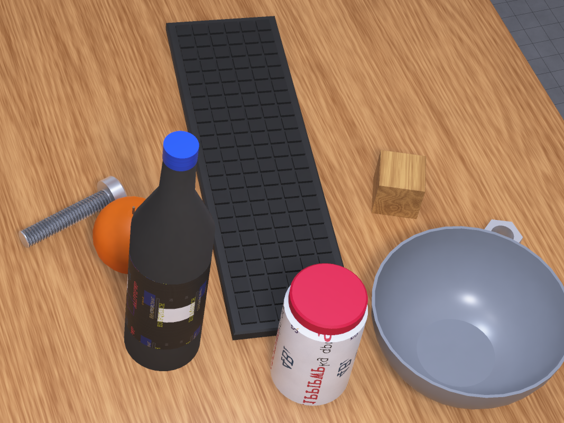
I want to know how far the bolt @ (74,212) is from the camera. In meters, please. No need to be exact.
1.5 m.
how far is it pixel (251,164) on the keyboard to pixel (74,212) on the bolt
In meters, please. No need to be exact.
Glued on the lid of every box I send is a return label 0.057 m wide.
0.2 m.
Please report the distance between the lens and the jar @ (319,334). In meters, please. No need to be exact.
1.3 m.
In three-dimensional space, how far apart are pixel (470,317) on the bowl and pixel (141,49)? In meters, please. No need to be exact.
0.5 m.
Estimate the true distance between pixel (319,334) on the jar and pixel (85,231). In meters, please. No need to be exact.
0.3 m.
